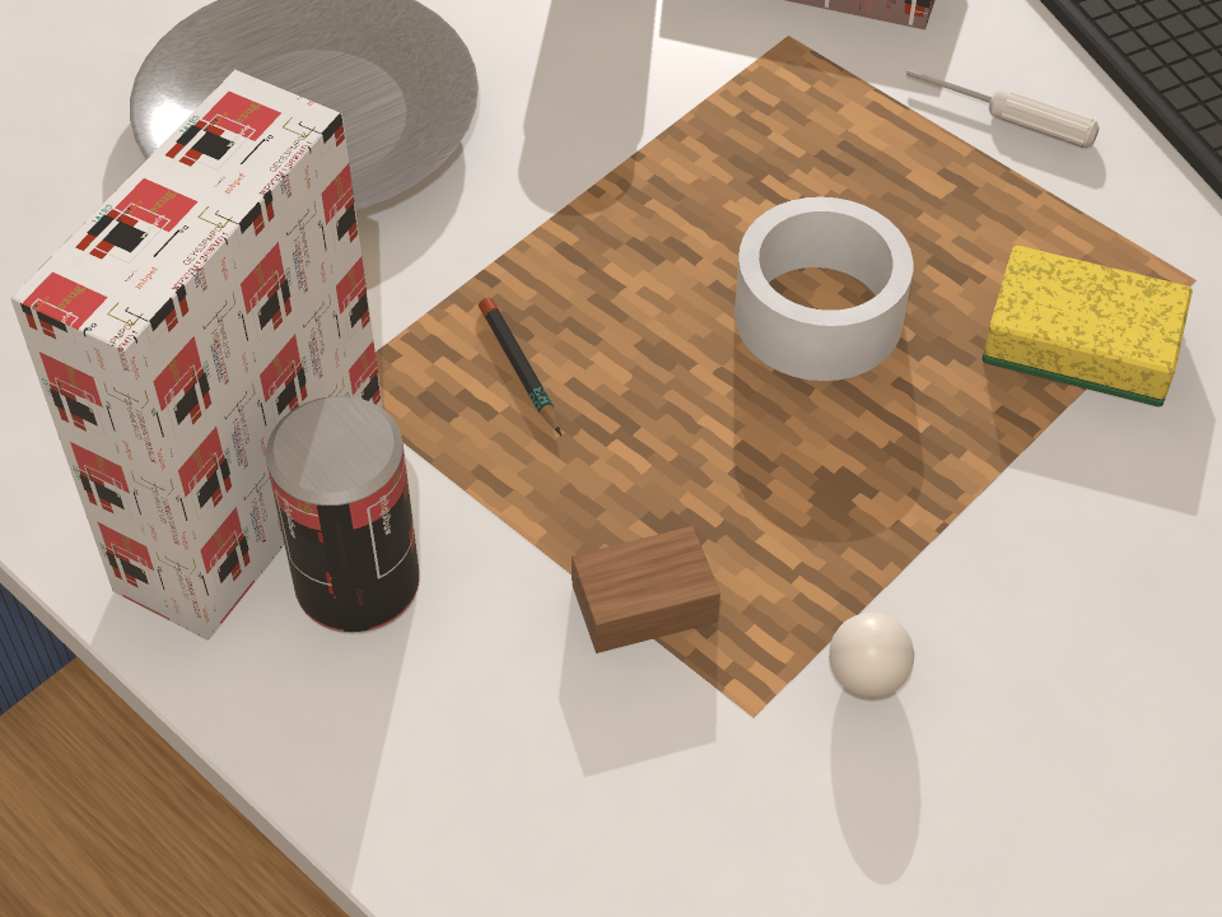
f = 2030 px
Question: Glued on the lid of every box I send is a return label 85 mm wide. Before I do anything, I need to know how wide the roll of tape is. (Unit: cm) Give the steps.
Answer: Depth ≈ 113.8 cm
Endpoints: (738, 281), (908, 296)
Size in pixels = √((908 − 738)² + (296 − 281)²) = 171 px
True size = depth × size in pixels / focal length = 113.8 × 171 / 2030 = 9.6 cm
